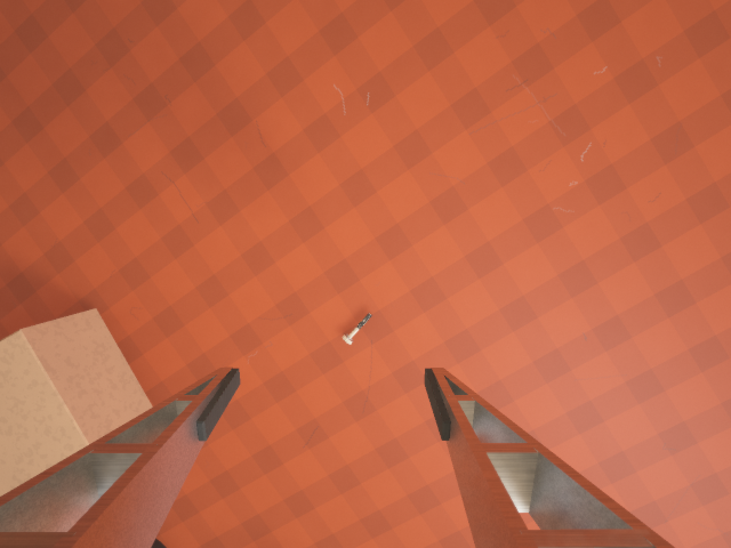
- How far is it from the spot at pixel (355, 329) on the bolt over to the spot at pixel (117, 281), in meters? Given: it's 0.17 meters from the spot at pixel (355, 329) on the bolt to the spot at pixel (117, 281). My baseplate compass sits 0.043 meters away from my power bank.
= 0.17
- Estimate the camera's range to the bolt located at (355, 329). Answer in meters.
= 0.228
